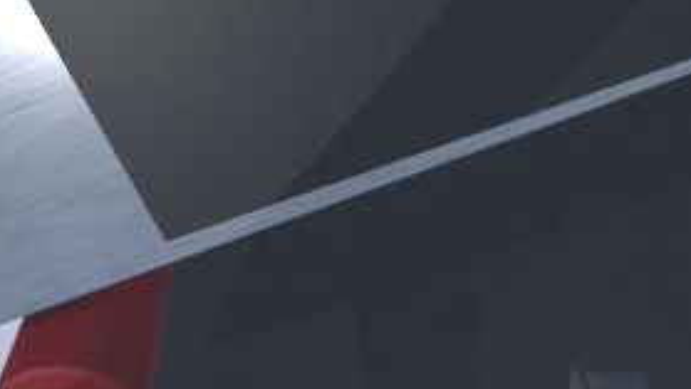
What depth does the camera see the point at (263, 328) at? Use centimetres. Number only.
96.5
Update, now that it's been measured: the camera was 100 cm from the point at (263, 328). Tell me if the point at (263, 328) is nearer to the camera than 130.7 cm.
Yes.
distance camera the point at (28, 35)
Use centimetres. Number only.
39.2
